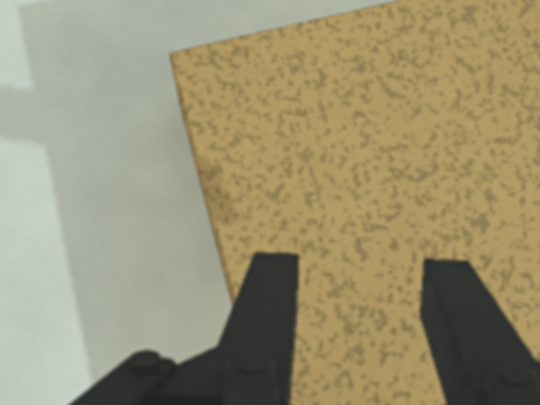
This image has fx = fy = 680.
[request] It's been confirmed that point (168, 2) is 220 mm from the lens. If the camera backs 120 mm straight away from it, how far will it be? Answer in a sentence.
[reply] It works out to 340 mm.
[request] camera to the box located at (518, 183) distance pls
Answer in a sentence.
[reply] The box located at (518, 183) is at a depth of 171 mm.
